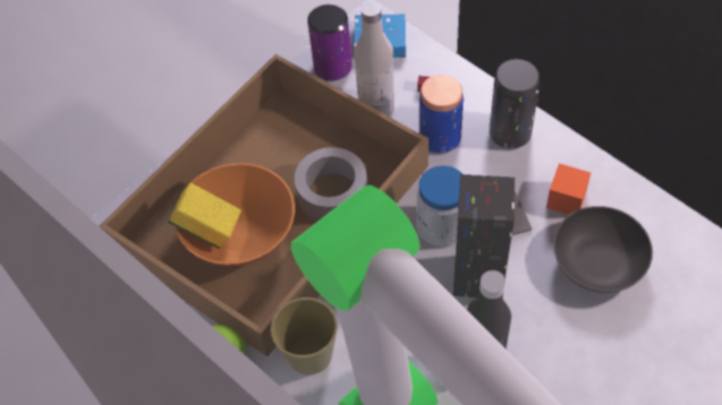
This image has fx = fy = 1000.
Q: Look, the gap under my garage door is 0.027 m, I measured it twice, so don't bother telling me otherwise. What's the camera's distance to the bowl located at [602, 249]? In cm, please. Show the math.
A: Real size ≈ 14.6 cm
Edges: (553, 249), (652, 249)
Size in pixels = 652 - 553 = 99 px
Distance = focal length * real size / size in pixels = 1000 * 14.6 / 99 = 147.5 cm
